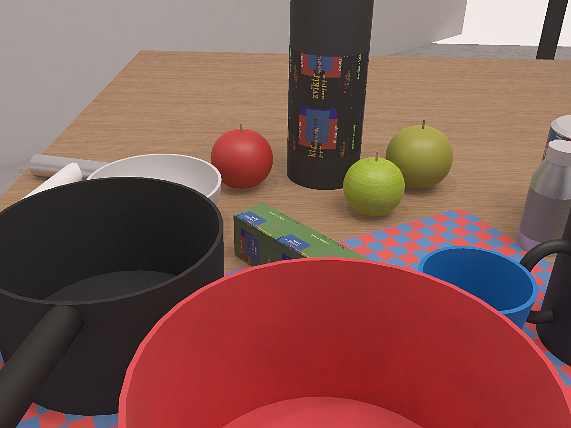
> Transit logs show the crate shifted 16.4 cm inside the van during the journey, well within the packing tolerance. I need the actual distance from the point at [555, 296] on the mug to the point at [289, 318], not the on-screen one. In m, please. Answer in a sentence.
In the real scene, the point at [555, 296] on the mug and the point at [289, 318] are separated by 0.211 m, point to point.
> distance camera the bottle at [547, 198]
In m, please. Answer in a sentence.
Along the camera's viewing axis, the bottle at [547, 198] is 0.54 m out.
